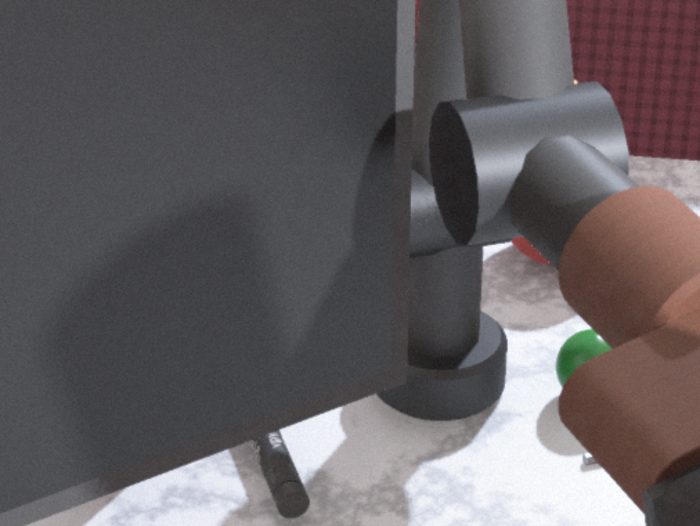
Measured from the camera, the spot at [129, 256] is 66.4 cm away.
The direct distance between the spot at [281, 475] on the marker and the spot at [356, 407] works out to 9.1 cm.
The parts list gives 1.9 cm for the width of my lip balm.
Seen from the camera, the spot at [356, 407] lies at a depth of 96.3 cm.
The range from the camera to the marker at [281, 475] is 88.6 cm.
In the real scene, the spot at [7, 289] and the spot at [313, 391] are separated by 16.5 cm, point to point.
